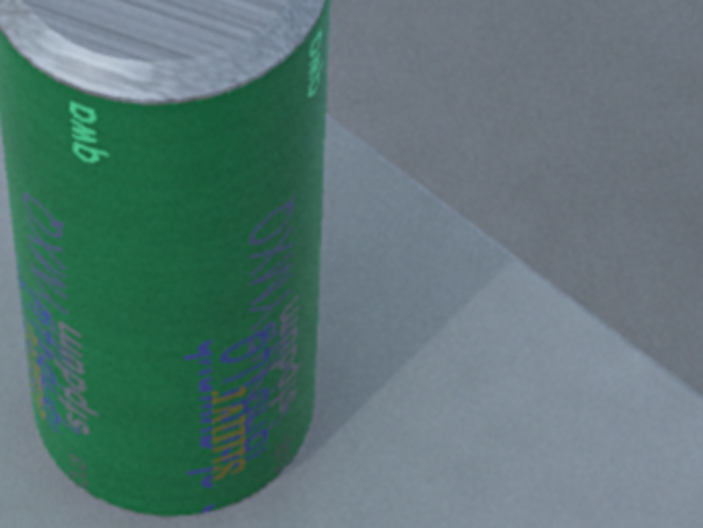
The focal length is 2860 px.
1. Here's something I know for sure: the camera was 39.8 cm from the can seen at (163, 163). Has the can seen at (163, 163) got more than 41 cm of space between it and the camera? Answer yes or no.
No
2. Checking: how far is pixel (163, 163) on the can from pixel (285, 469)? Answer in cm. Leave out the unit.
10.3
